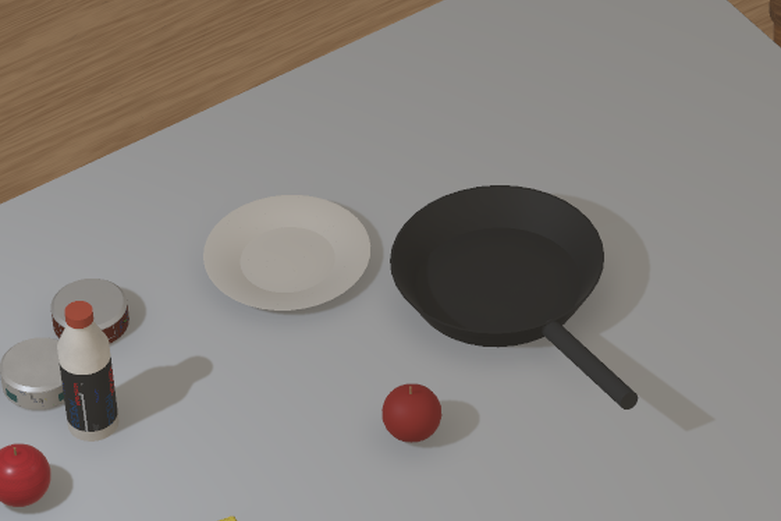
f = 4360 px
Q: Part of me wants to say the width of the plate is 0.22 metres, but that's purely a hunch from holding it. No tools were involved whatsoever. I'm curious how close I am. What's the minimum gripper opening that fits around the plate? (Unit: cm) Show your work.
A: Depth ≈ 493.2 cm
Edges: (203, 252), (369, 252)
Apparent size = 369 − 203 = 166 px
Physical size = depth × apparent size / focal length = 493.2 × 166 / 4360 = 18.8 cm
